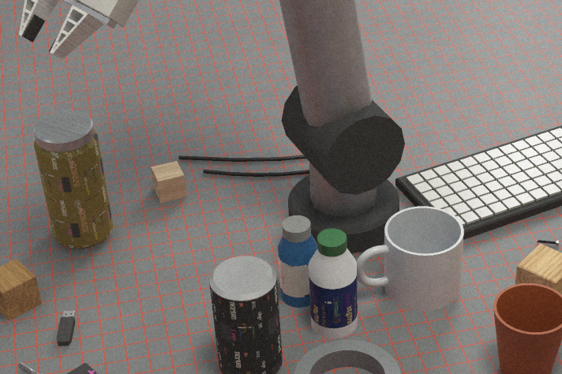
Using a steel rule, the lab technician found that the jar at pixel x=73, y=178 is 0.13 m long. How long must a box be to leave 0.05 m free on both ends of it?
It works out to 0.23 m.
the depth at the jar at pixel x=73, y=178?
Along the camera's viewing axis, the jar at pixel x=73, y=178 is 1.08 m out.
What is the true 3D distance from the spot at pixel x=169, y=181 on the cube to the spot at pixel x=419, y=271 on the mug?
The direct distance between the spot at pixel x=169, y=181 on the cube and the spot at pixel x=419, y=271 on the mug works out to 0.29 m.
